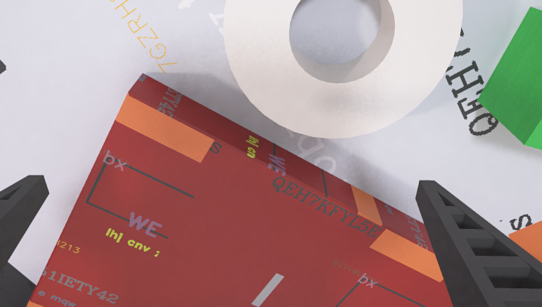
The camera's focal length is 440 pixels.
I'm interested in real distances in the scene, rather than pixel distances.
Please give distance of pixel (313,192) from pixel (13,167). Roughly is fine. Around 0.12 m, point to point.
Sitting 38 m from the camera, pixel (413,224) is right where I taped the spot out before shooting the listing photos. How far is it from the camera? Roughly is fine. It looks closer to 0.18 m, so I'd double-check that 38 m.
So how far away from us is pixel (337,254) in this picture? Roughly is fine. It's roughly 0.17 m from the lens.
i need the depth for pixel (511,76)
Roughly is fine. The depth is 0.15 m.
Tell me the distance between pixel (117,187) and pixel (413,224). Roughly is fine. That's roughly 0.12 m.
